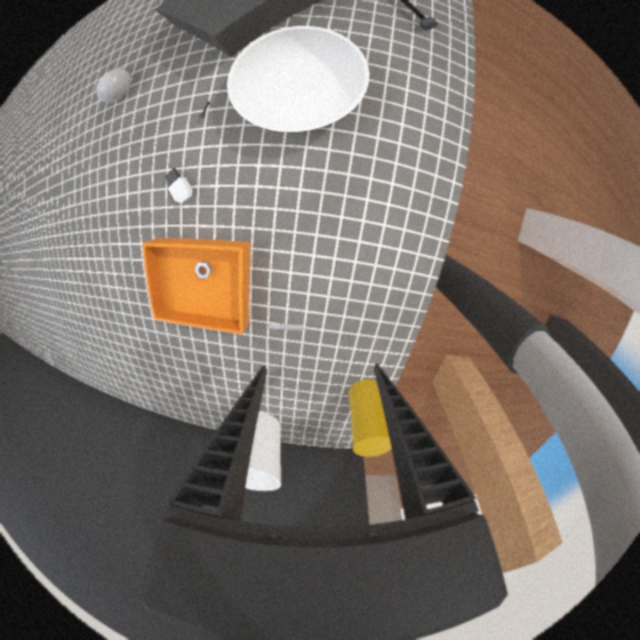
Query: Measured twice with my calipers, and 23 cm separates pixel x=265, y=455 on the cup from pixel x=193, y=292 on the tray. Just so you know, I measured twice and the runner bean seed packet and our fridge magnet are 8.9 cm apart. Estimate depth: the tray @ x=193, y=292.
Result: Depth: 24.7 cm.
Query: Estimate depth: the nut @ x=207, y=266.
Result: 22.3 cm.
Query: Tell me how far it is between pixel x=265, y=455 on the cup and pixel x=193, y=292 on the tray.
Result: Straight line: 23 cm.
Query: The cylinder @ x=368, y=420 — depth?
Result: Depth: 25 cm.
